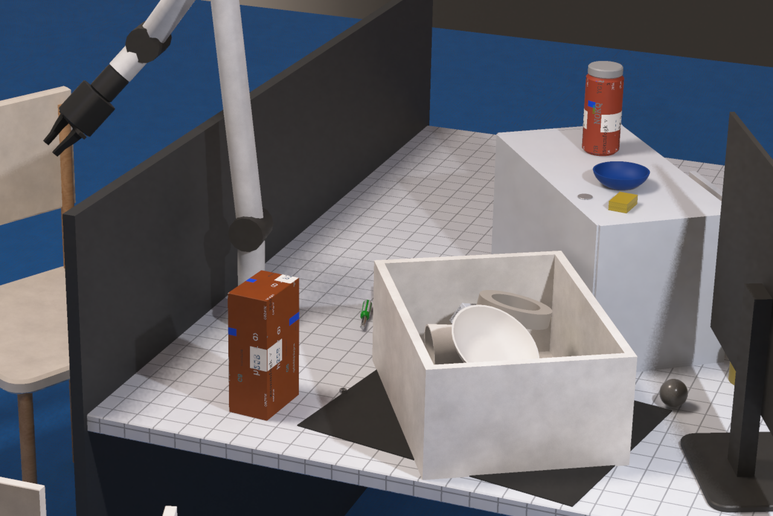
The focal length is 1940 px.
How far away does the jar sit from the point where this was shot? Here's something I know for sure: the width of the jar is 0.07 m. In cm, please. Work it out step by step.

Real size ≈ 7.0 cm (your figure)
Opposite edges: (584, 107), (621, 109)
Size in pixels = √((621 - 584)² + (109 - 107)²) = 37 px
Distance from the camera = focal length × real size / size in pixels = 1940 × 7.0 / 37 = 367.0 cm
